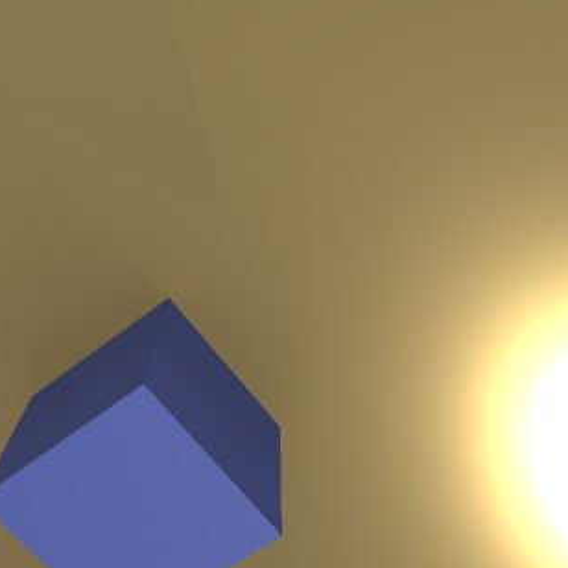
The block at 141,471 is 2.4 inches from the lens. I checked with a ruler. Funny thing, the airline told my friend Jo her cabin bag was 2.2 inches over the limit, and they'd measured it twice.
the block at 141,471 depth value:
2.4 inches
